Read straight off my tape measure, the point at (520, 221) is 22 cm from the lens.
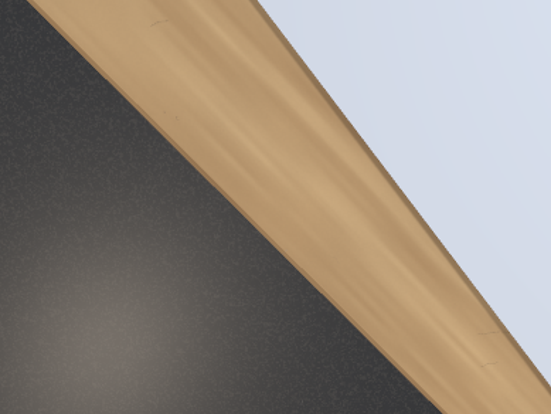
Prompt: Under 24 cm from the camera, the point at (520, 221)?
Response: Yes

